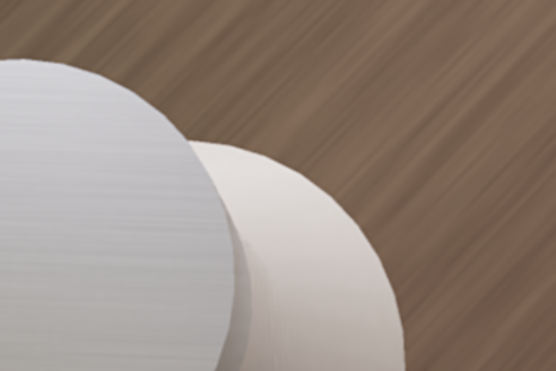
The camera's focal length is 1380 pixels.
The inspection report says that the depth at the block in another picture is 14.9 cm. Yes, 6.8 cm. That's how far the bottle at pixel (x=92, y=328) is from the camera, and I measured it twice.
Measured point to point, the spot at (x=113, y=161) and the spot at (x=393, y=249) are 17.5 cm apart.
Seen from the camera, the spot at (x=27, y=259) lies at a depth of 6.9 cm.
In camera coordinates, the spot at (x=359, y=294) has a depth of 12.7 cm.
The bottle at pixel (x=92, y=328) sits 6.8 cm from the camera.
